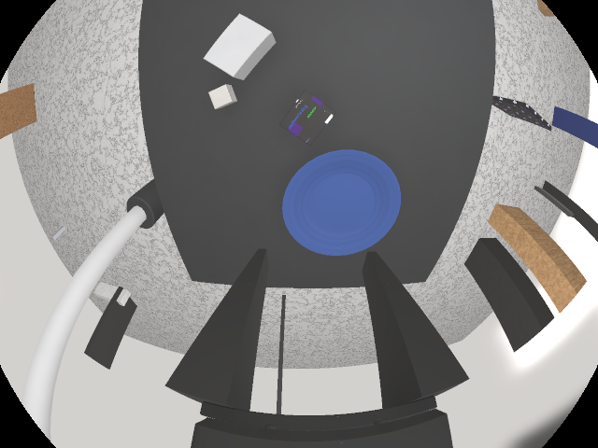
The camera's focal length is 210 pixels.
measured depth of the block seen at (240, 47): 19 cm
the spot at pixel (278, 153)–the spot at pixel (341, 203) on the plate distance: 15 cm
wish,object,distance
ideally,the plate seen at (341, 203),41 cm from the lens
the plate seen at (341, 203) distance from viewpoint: 39 cm
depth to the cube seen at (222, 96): 25 cm
